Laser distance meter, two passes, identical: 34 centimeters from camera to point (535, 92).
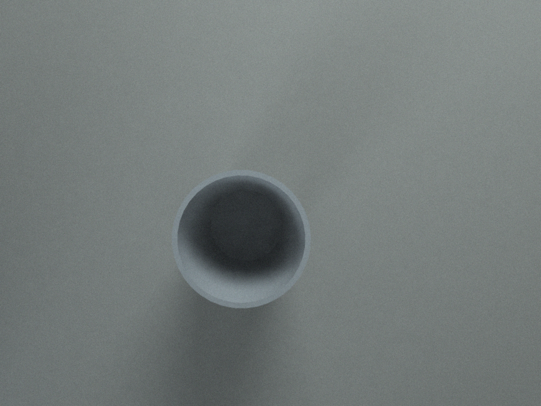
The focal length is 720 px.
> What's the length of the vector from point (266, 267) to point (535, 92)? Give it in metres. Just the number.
0.152
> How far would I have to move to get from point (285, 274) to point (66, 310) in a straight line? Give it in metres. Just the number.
0.12
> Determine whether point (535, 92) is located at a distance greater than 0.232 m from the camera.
yes
